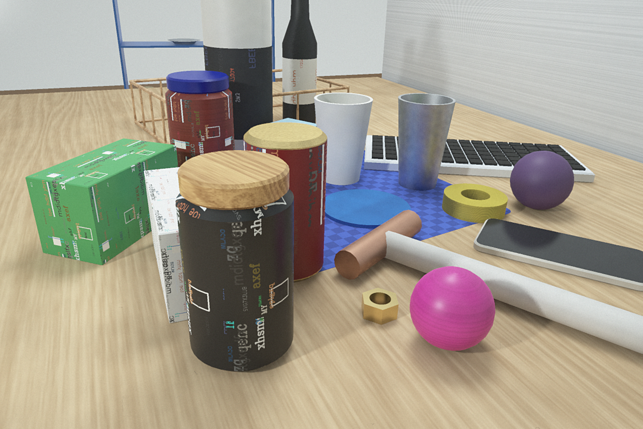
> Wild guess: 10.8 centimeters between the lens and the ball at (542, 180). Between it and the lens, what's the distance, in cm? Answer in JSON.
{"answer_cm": 53.3}
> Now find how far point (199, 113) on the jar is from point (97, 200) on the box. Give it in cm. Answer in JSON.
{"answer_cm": 16.5}
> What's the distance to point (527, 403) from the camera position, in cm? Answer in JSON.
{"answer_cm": 30.2}
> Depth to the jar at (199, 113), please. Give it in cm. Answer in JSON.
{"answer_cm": 53.7}
